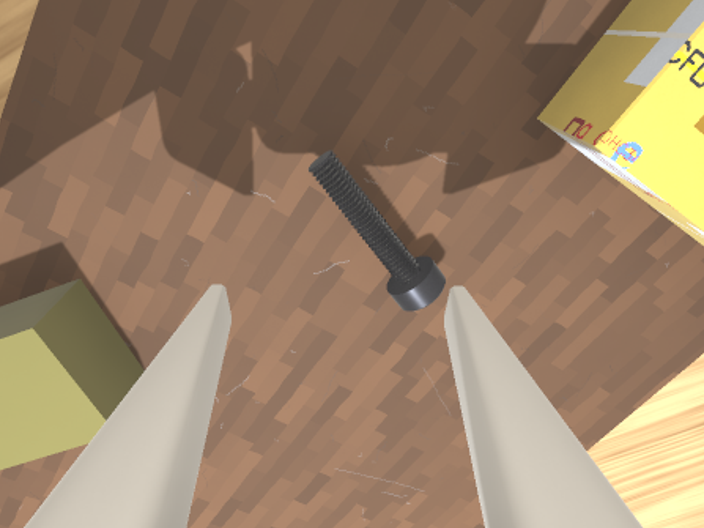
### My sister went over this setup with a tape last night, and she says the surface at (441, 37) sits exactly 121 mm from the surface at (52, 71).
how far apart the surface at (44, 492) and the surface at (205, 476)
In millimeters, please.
80 mm

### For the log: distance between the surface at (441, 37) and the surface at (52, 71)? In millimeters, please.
121 mm

